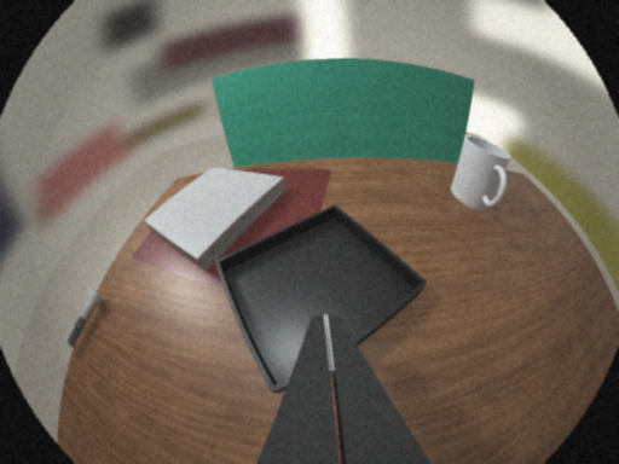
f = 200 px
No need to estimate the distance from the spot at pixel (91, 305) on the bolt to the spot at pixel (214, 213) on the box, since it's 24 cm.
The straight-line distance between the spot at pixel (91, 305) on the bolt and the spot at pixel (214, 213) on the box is 24 cm.
